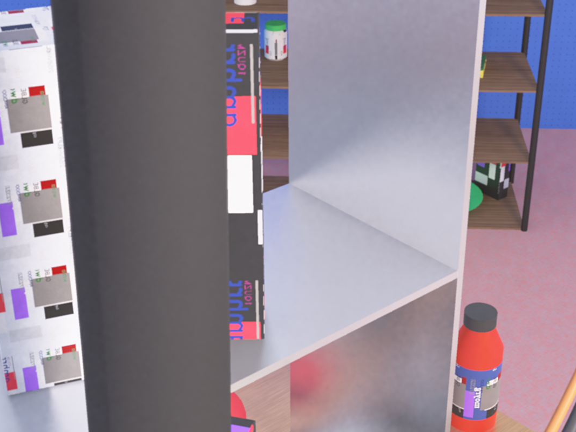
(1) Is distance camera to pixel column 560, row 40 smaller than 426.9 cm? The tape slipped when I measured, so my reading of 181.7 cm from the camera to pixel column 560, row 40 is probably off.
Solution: yes
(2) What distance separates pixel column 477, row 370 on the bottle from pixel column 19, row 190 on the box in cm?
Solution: 53.8 cm
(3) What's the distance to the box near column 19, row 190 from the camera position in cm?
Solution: 56.3 cm
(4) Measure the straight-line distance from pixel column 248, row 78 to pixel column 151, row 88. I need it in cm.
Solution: 20 cm
